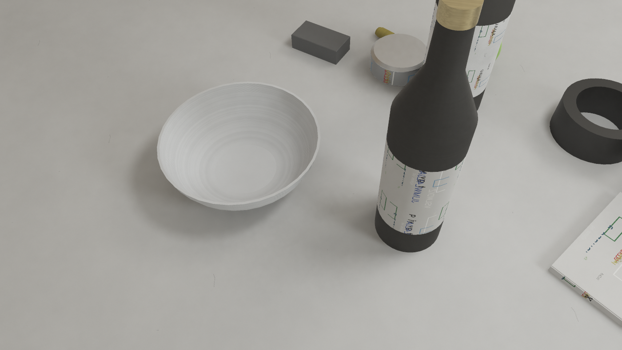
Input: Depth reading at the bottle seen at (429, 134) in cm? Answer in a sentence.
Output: I'd estimate 41.1 cm.
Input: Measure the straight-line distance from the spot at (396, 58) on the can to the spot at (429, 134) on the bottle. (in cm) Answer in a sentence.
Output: My estimate is 32.9 cm.
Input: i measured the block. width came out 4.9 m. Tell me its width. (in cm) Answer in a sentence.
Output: I think there's been a mix-up: it looks like 4.9 cm, not 4.9 m.
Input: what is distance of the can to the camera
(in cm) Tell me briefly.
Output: Somewhere near 71.1 cm.
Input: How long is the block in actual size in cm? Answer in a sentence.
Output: That's around 8.7 cm.
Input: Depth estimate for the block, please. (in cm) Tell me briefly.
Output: Roughly 75.2 cm from the viewpoint.
